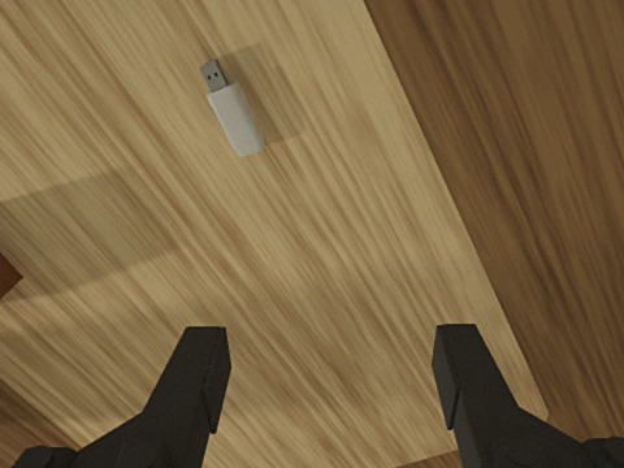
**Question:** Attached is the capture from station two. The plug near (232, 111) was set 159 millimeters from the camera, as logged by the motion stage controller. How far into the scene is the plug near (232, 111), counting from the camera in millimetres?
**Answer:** 159

